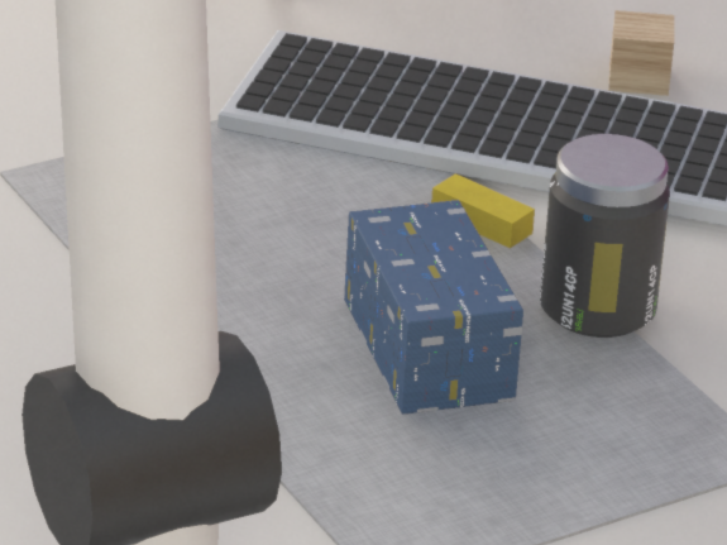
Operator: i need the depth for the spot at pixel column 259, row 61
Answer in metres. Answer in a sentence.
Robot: The spot at pixel column 259, row 61 sits 2.24 m from the camera.
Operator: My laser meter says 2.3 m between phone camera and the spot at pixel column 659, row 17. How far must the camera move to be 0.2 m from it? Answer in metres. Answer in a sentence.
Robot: That would be 2.1 m.
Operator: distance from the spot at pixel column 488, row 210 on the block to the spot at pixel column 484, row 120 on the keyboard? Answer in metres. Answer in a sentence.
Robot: The spot at pixel column 488, row 210 on the block and the spot at pixel column 484, row 120 on the keyboard are 0.12 m apart.
